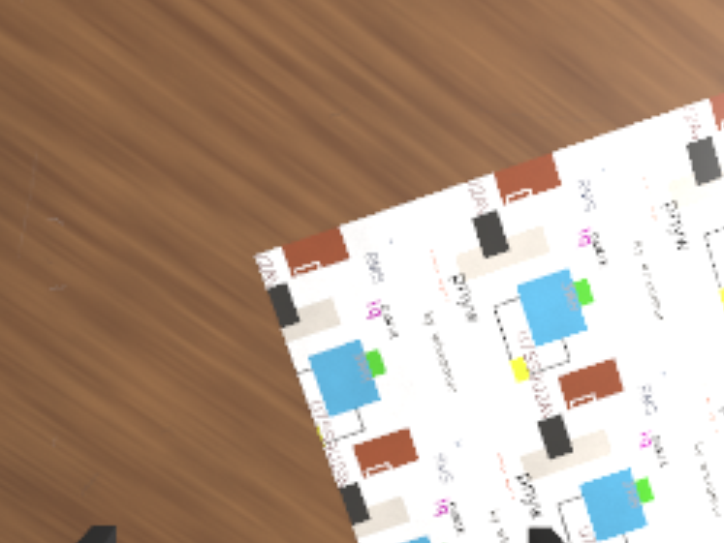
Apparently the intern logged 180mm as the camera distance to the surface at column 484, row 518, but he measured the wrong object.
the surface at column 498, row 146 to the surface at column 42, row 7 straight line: 184mm
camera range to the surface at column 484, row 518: 294mm
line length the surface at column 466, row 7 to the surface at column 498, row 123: 46mm
